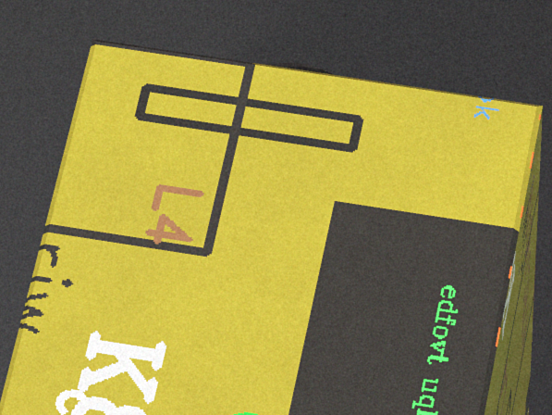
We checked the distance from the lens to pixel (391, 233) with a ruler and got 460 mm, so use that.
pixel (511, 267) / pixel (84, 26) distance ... 164 mm
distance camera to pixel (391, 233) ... 460 mm
